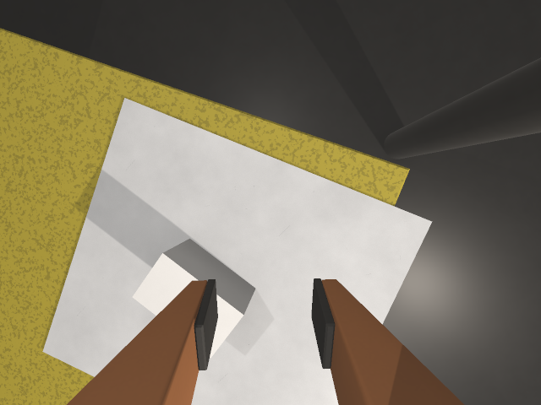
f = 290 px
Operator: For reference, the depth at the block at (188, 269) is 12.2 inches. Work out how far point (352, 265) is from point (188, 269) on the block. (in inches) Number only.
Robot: 7.6
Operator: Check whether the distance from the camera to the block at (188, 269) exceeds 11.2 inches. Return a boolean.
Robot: true
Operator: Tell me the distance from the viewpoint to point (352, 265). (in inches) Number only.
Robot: 14.1
